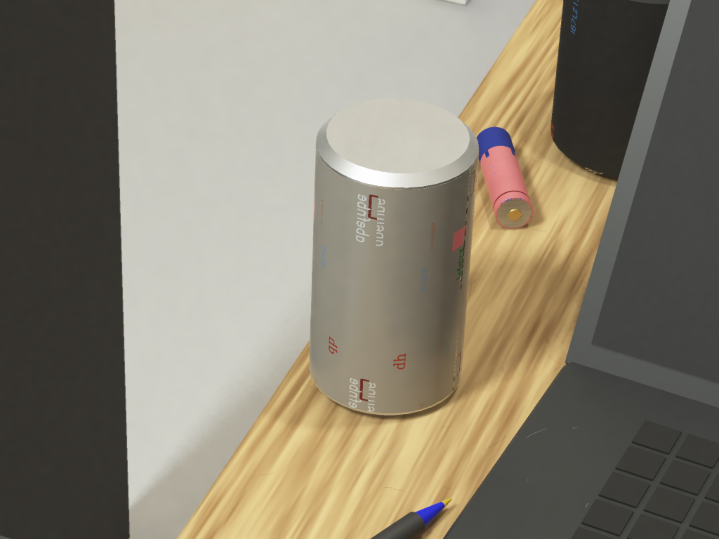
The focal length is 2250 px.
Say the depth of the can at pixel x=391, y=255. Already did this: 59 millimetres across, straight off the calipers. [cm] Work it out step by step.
Actual size = 5.9 cm (given)
Edge pixels: (312, 253), (470, 261)
Size in pixels = √((470 - 312)² + (261 - 253)²) = 158 px
Distance = focal length × actual size / size in pixels = 2250 × 5.9 / 158 = 84.0 cm
